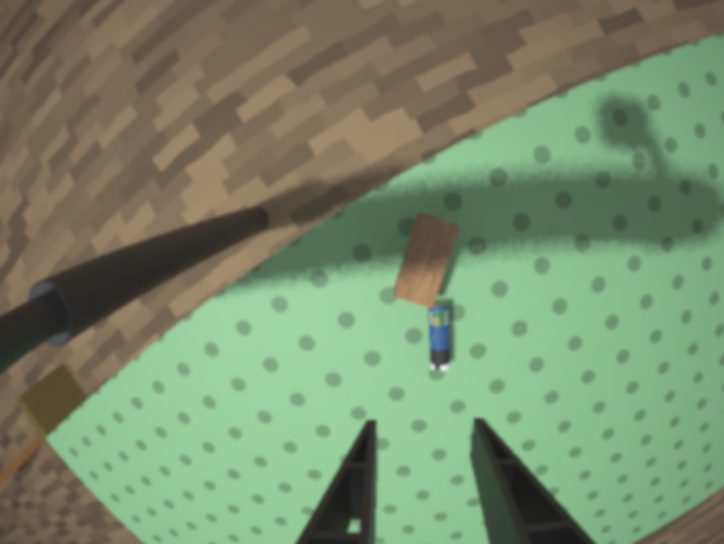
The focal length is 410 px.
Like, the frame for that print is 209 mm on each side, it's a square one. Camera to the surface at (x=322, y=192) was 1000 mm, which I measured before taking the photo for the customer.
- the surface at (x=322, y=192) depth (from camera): 1000 mm
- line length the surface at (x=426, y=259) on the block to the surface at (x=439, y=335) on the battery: 64 mm
